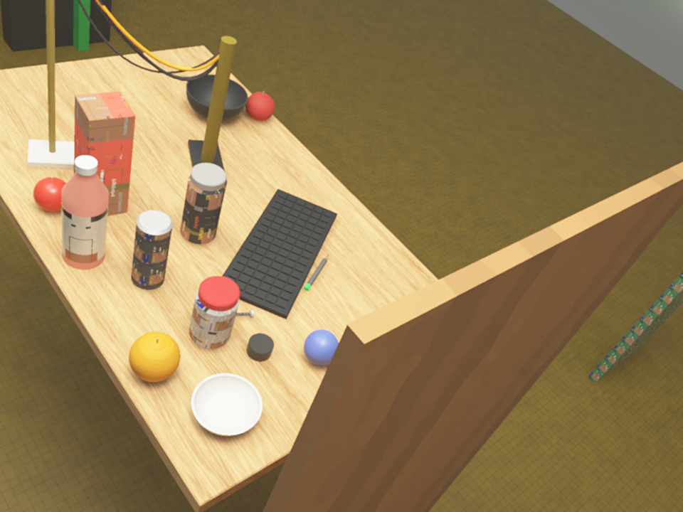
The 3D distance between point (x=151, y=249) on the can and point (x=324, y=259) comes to 13 inches.
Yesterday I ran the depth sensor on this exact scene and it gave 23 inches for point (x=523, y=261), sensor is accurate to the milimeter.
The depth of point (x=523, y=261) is 23 inches.
